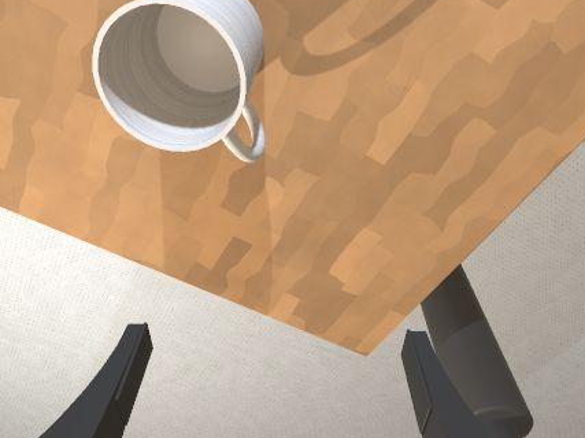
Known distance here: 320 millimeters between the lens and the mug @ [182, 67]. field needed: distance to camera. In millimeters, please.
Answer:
320 millimeters
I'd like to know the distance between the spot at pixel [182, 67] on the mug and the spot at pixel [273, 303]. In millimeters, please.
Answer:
257 millimeters
